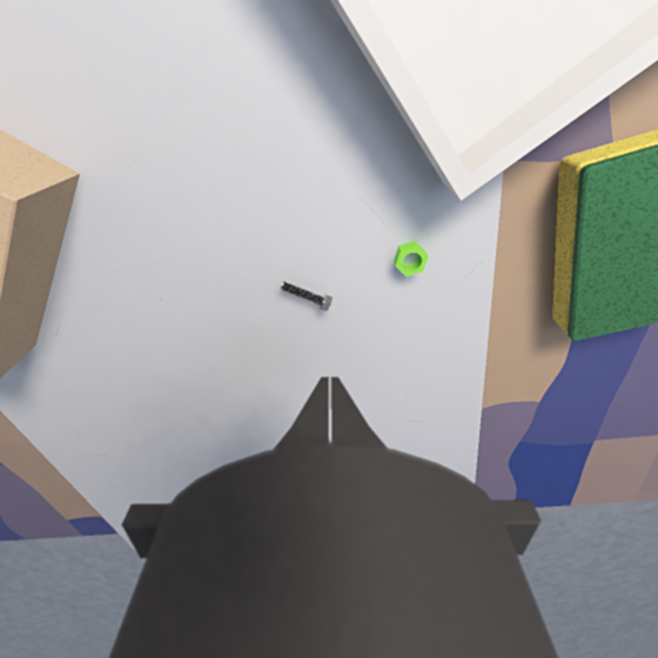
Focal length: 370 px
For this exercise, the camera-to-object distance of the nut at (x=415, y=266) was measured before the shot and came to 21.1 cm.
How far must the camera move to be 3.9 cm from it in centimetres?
17.2

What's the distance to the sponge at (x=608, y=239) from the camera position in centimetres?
18.1

